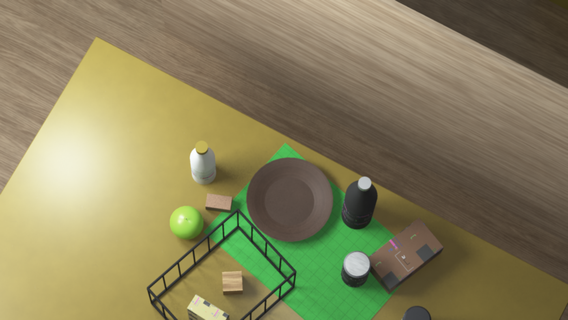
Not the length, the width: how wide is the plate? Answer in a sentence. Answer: The true width of the plate is 0.7 ft.
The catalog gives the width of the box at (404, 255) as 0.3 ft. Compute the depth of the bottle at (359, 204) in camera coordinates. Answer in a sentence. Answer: The bottle at (359, 204) is at a depth of 12.3 ft.
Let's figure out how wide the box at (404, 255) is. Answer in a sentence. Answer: Width-wise, the box at (404, 255) comes in at 0.3 ft.
